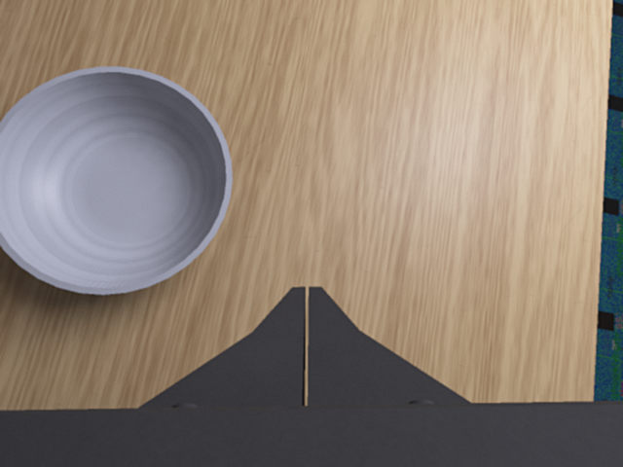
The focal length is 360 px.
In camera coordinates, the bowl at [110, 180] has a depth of 20 centimetres.
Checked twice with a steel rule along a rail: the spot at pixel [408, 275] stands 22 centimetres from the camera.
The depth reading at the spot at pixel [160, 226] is 20 centimetres.
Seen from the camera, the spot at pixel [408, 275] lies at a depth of 22 centimetres.
